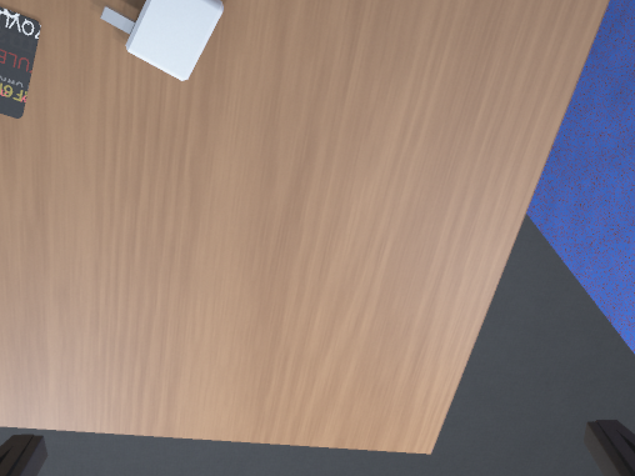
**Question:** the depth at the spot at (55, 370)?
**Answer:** About 43.3 cm.

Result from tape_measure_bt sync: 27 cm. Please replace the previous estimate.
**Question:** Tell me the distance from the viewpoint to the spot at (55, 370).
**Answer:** 27 cm.

